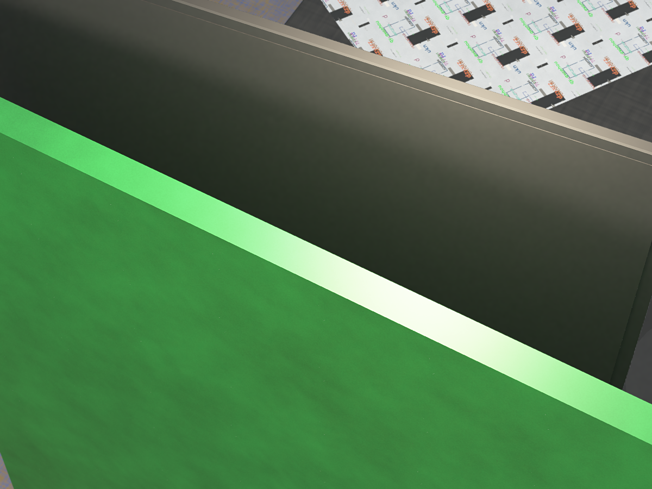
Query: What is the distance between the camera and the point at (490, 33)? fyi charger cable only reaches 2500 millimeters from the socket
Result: ~1416 millimeters
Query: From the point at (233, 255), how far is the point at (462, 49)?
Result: ~622 millimeters
